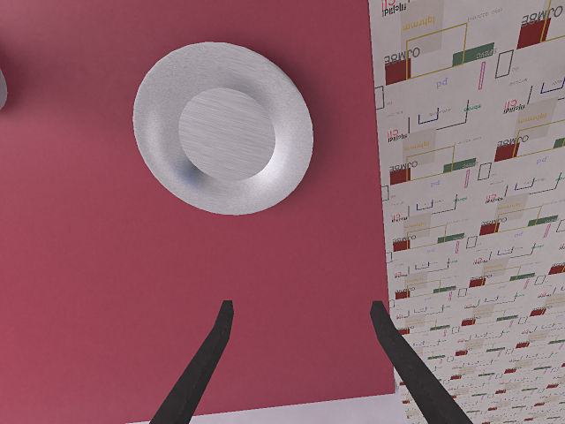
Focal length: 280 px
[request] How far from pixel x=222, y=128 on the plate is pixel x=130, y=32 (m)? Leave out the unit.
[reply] 0.113
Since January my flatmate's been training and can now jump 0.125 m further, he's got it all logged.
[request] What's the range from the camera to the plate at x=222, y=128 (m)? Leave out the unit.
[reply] 0.296
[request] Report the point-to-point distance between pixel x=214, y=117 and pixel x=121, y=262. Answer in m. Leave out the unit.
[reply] 0.281
